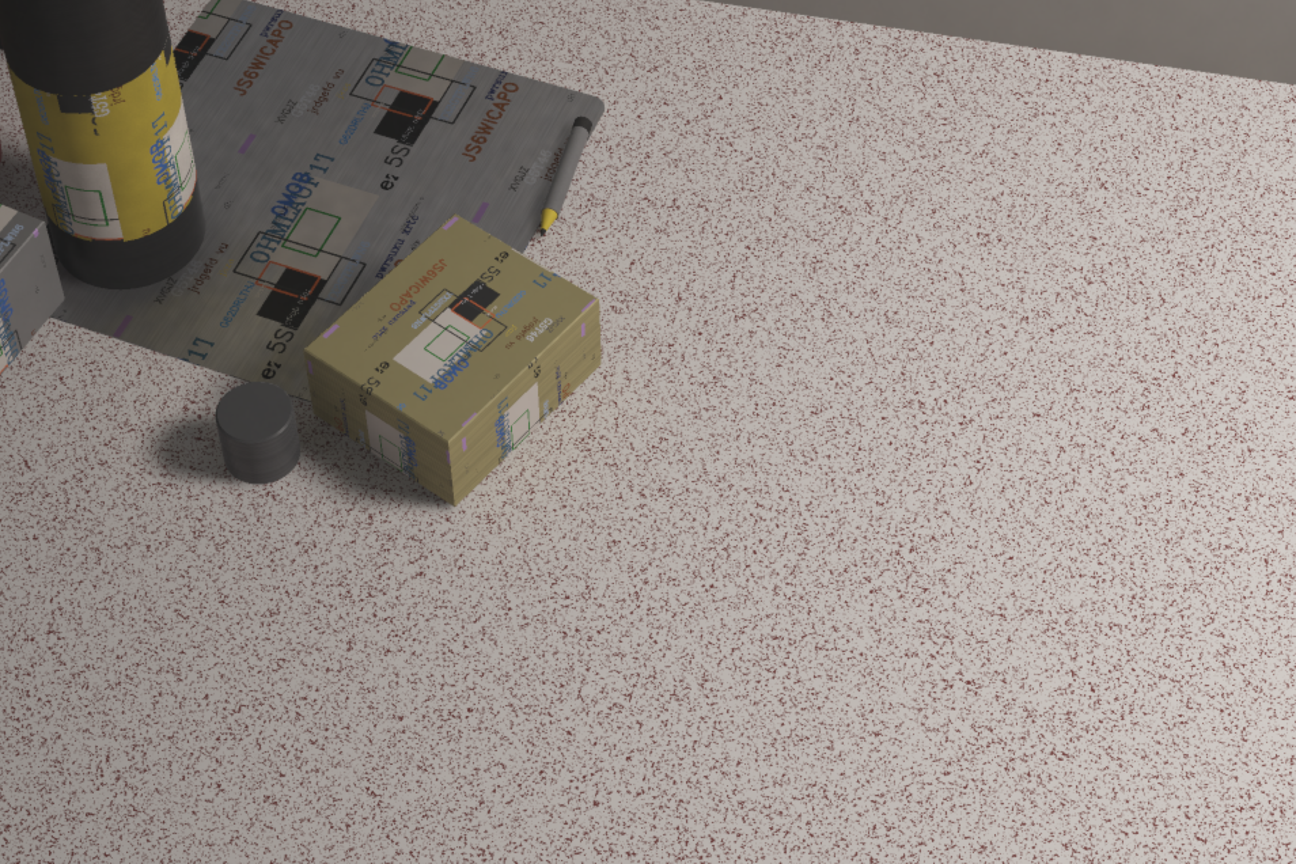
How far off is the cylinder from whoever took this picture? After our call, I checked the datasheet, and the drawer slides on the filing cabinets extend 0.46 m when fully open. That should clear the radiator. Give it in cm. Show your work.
Physical span ~ 4.0 cm
Opposite edges: (220, 439), (295, 426)
Span in pixels = sqrt((295 - 220)**2 + (439 - 426)**2) = 76 px
Focal length ~ 2730 px
Distance from the camera = focal length * physical span / span in pixels = 2730 * 4.0 / 76 = 143.7 cm
